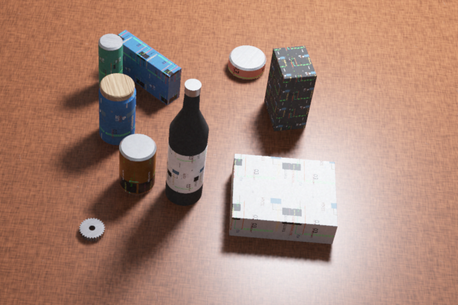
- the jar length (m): 0.15
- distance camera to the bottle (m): 1.8
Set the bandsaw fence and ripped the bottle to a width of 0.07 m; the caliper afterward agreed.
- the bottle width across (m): 0.07
